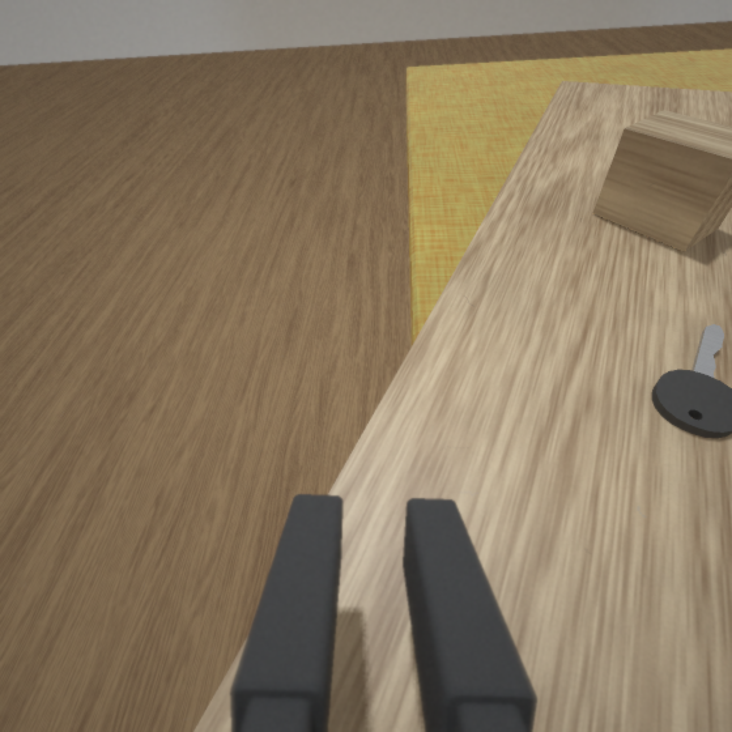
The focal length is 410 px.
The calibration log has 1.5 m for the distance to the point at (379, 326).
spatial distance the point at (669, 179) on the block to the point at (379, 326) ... 1.28 m
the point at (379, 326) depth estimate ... 1.5 m
